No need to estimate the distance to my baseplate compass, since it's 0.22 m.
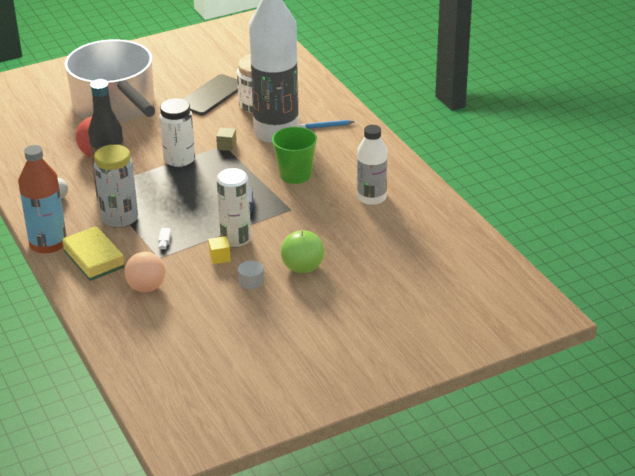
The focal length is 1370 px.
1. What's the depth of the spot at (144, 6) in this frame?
About 4.78 m
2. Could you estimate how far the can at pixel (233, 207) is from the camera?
About 2.31 m
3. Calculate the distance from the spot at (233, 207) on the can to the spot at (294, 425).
About 0.45 m
